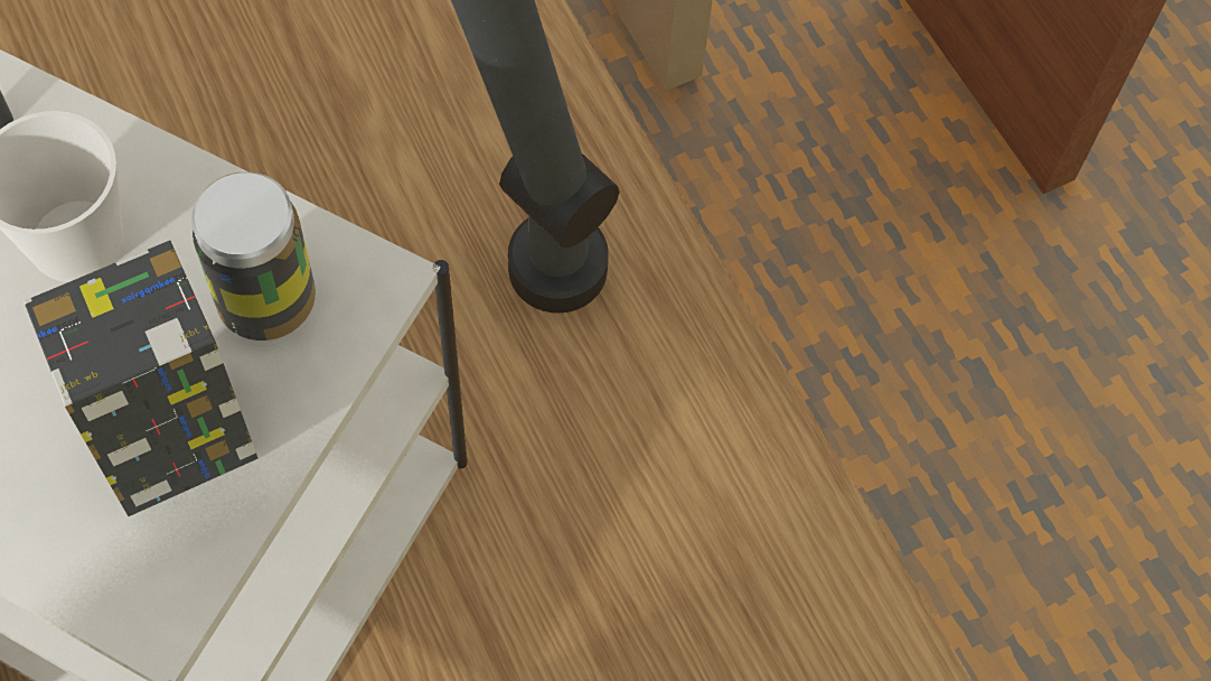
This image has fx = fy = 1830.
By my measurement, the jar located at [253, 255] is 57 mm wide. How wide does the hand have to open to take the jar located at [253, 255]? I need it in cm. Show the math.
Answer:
Real span = 5.7 cm (given)
Answer: 5.7 cm
